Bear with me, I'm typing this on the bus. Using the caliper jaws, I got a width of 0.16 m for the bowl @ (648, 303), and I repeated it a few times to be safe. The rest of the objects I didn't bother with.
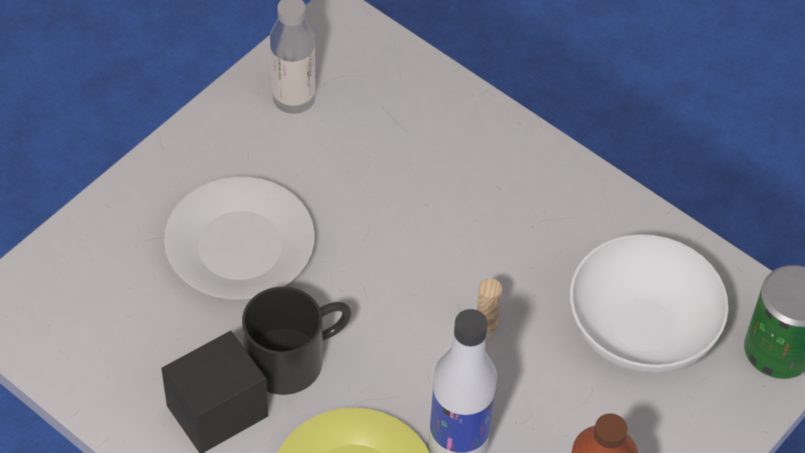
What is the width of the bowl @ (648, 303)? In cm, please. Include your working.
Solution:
True size = 16.0 cm (given)
There's nothing to calculate: the width is 16.0 cm.
